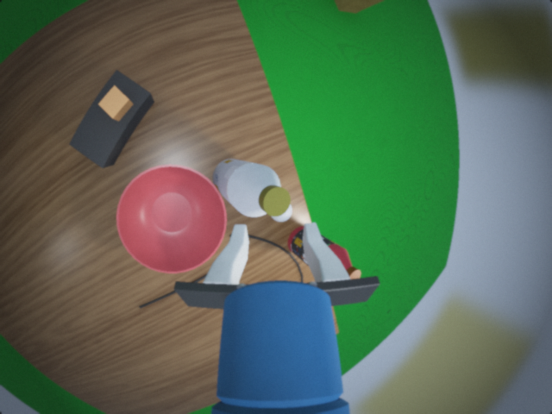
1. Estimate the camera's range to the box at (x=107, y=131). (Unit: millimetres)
207 mm
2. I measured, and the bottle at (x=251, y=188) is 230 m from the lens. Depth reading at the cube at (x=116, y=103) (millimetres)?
182 mm
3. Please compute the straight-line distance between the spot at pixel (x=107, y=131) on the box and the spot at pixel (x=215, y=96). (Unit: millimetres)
183 mm
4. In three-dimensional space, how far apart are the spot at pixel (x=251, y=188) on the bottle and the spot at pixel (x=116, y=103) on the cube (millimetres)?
198 mm
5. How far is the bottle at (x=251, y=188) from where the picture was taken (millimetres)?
230 m can't be right. It looks like about 226 mm.
